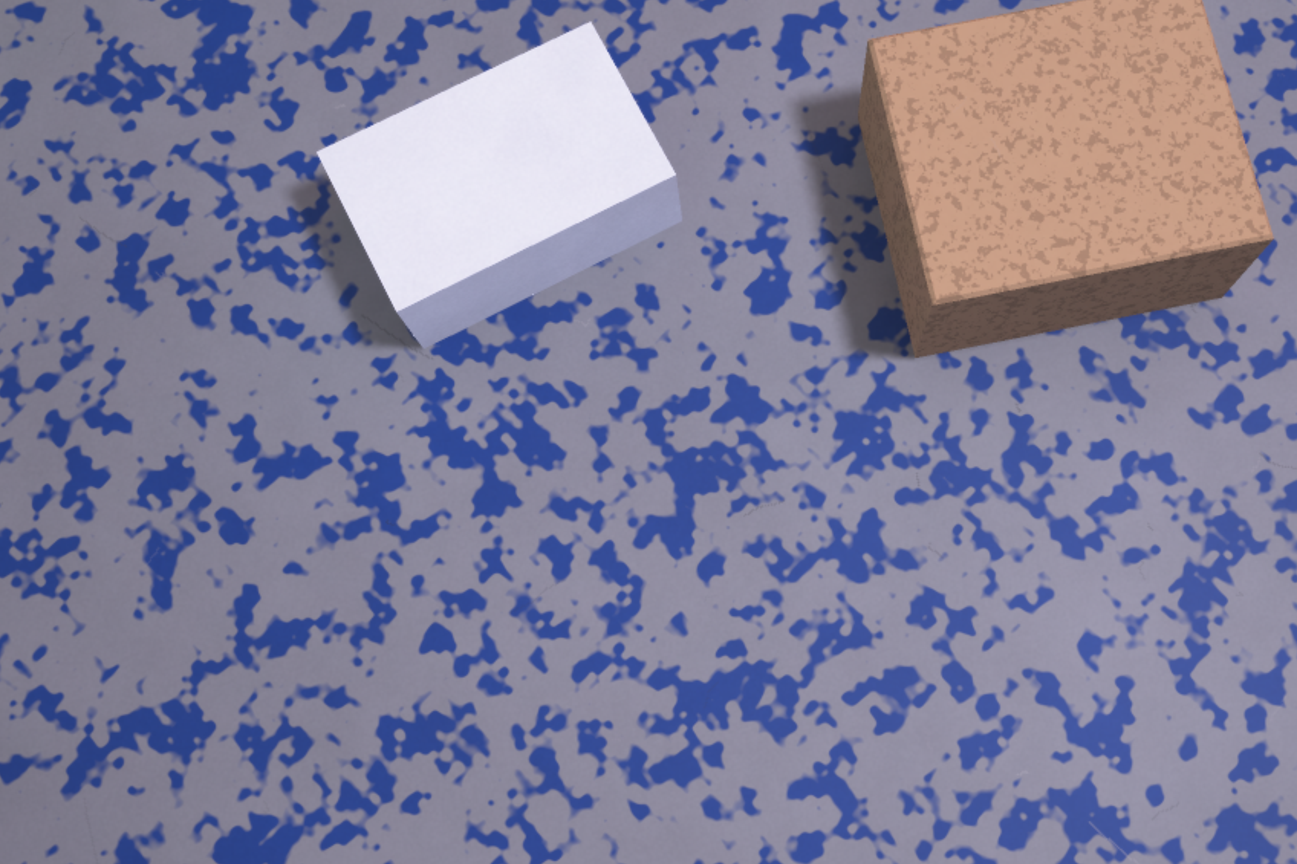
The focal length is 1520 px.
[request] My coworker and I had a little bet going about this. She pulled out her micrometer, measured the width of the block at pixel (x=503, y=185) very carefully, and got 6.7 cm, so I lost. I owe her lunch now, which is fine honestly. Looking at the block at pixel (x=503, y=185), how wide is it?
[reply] You said it's 6.7 cm.
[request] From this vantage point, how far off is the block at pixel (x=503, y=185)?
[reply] 33.4 cm.
